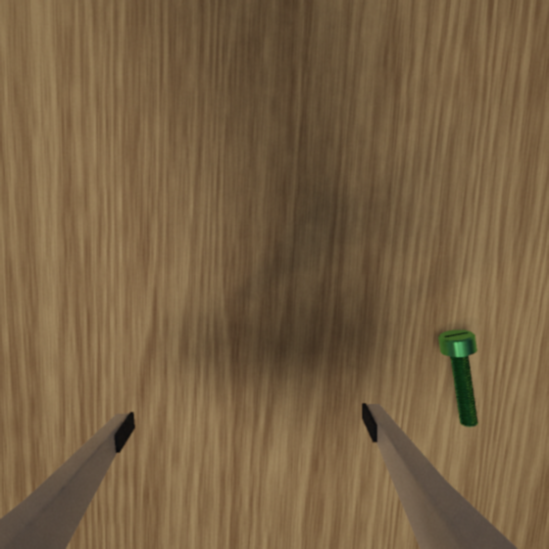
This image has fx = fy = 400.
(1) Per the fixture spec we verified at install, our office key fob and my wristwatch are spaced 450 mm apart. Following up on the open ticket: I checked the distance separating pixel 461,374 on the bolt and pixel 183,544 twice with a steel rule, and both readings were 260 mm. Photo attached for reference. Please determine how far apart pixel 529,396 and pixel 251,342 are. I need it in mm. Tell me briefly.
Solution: The vector from pixel 529,396 to pixel 251,342 has a length of 217 mm.
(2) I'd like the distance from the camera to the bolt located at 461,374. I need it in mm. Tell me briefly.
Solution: The camera sees the bolt located at 461,374 at a depth of 288 mm.
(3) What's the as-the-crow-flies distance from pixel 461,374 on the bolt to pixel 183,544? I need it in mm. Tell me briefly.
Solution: Straight-line distance, pixel 461,374 on the bolt to pixel 183,544: 260 mm.
